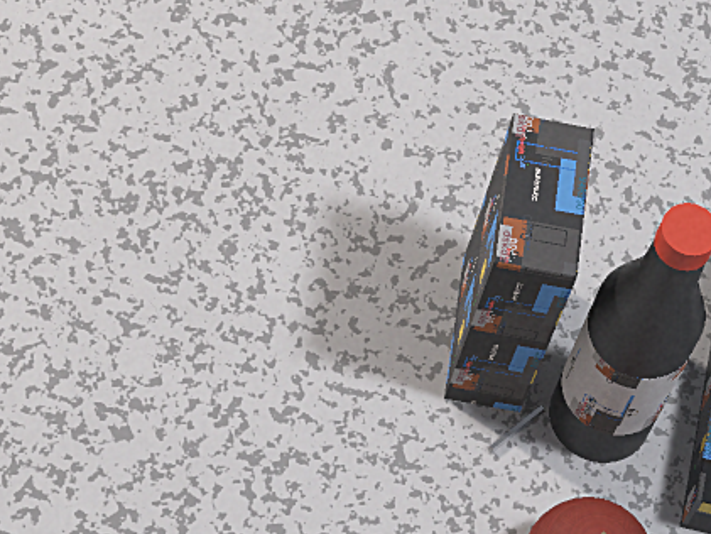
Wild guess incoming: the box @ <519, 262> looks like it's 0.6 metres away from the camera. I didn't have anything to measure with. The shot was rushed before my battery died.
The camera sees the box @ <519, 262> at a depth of 1.48 metres.
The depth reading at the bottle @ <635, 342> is 1.5 metres.
